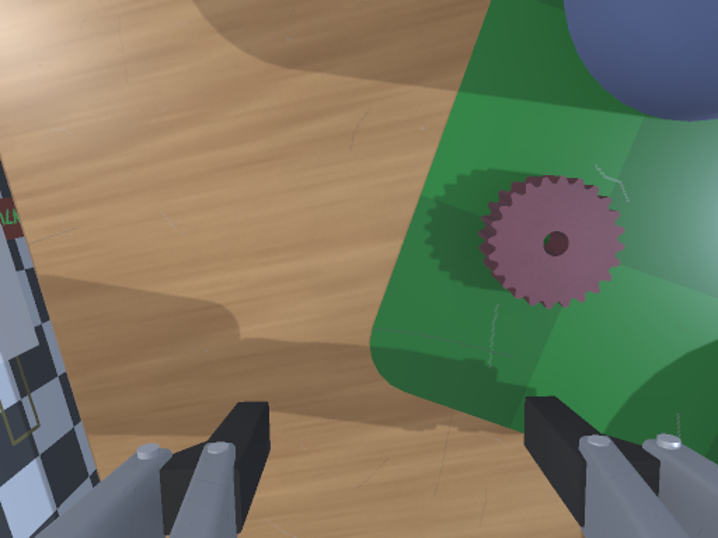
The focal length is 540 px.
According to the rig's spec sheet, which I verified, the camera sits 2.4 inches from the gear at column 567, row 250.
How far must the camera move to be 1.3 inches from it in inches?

1.1

